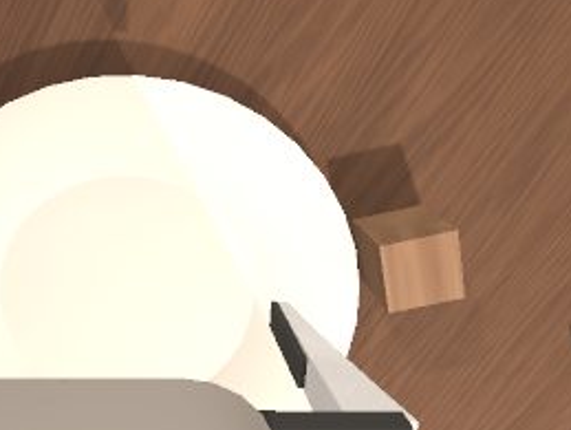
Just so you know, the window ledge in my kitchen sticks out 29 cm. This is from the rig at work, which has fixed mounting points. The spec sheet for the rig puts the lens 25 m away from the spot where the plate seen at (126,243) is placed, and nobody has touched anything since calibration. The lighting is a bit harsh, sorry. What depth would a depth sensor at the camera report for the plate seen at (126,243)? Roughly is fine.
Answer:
It looks closer to 25 cm, so I'd double-check that 25 m.
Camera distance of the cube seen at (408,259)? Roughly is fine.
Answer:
Approximately 26 cm
